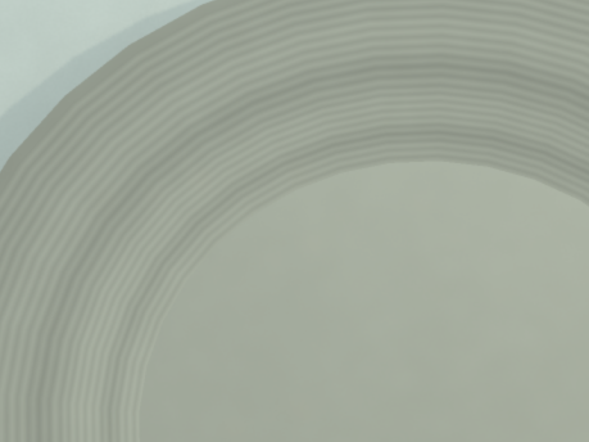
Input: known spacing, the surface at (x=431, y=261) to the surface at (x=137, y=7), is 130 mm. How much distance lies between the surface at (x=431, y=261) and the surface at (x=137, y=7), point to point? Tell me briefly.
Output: 130 mm, going by the figure you gave.
